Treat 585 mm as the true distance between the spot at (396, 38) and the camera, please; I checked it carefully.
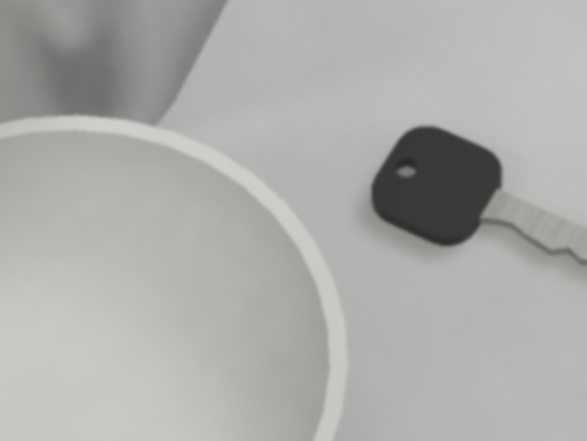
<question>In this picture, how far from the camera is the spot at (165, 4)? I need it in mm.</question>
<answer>555</answer>
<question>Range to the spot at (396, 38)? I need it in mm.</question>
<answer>585</answer>
